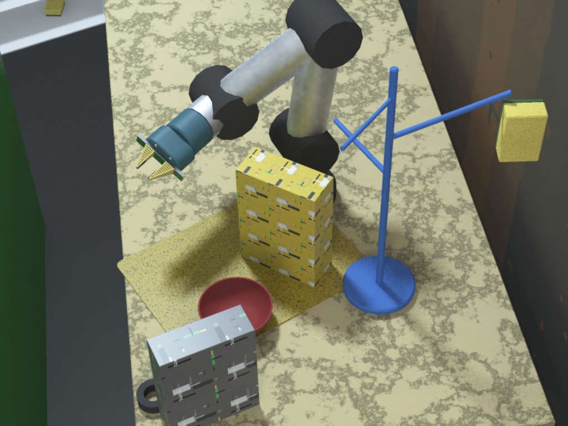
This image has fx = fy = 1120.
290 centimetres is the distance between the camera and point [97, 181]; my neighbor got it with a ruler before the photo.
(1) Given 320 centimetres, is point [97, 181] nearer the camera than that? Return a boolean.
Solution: True
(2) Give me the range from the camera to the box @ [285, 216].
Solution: That's 161 centimetres.
